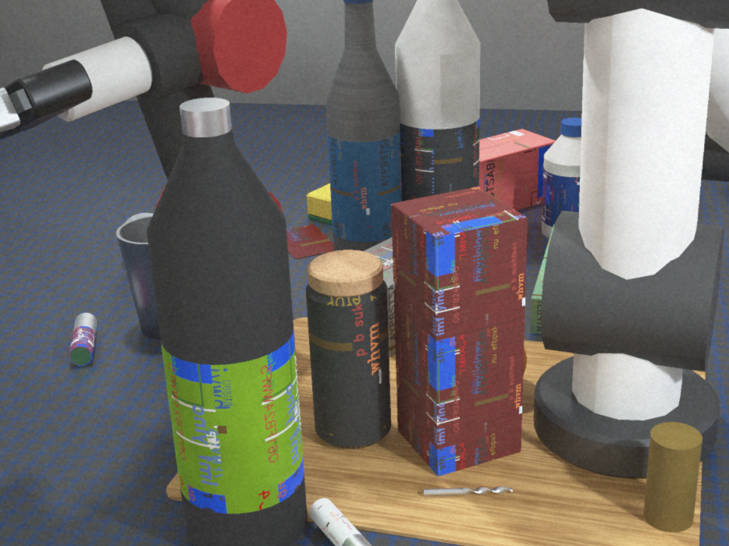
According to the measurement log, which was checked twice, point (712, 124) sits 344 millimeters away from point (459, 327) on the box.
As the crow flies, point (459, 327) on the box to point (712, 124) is 344 millimeters.
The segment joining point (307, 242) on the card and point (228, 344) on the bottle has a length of 667 millimeters.
